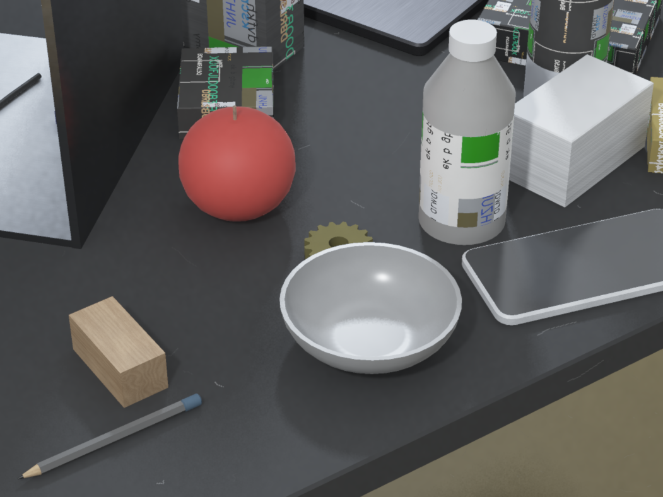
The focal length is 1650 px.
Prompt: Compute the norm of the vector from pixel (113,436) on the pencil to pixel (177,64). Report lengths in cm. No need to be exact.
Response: 41 centimeters

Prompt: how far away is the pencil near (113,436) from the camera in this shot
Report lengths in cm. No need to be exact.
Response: 97 centimeters

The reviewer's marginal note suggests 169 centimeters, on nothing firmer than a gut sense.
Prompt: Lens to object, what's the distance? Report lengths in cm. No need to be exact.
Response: 97 centimeters

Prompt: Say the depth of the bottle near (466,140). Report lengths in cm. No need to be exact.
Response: 107 centimeters

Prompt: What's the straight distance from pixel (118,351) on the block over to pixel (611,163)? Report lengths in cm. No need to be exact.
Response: 40 centimeters

